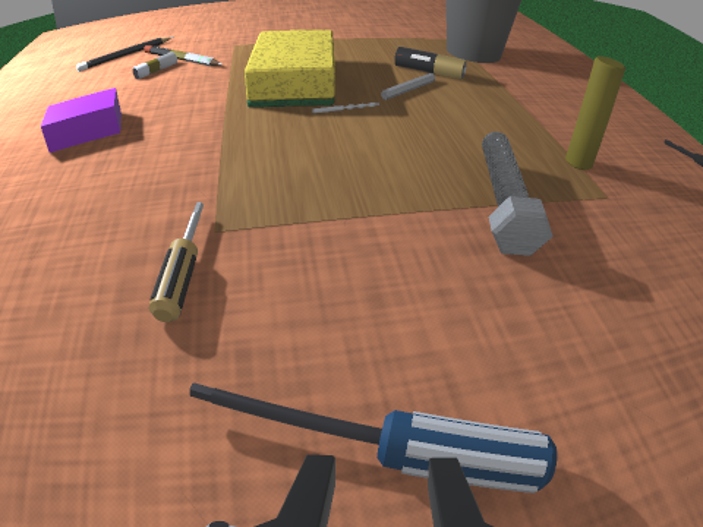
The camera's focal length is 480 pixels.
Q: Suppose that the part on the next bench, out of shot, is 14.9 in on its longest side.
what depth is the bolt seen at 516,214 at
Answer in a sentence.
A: That's 9.4 in.
